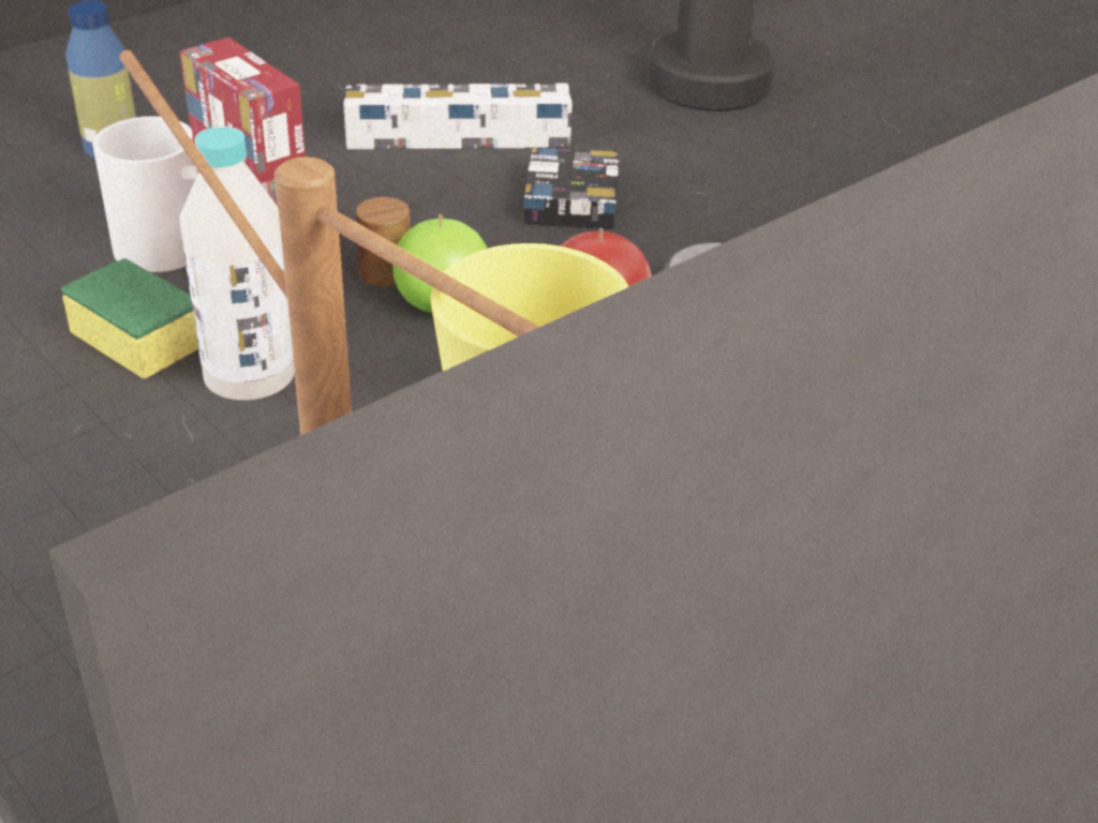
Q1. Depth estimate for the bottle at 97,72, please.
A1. 120.1 centimetres

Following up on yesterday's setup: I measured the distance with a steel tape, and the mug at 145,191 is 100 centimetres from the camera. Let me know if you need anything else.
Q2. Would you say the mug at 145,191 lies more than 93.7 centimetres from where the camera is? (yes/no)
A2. yes

